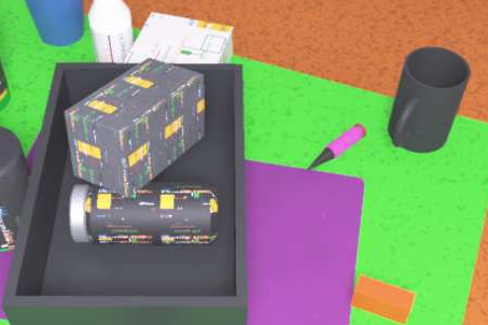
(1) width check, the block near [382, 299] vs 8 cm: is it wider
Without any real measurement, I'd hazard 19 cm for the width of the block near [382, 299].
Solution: Nope.
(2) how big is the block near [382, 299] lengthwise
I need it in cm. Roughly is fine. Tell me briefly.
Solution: The span of the block near [382, 299] along its longest direction is 5 cm.
